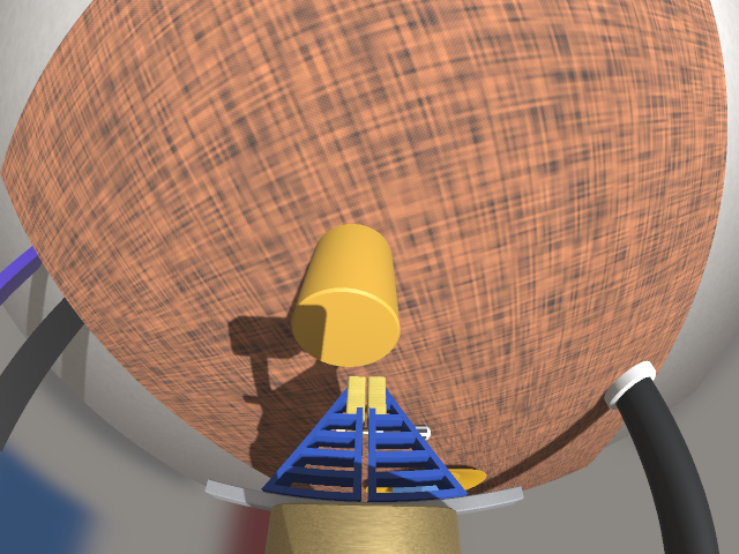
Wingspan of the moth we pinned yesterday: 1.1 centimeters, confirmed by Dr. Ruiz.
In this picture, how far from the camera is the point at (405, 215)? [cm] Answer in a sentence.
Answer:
Relative to the camera, the point at (405, 215) sits at a depth of 16.1 centimeters.
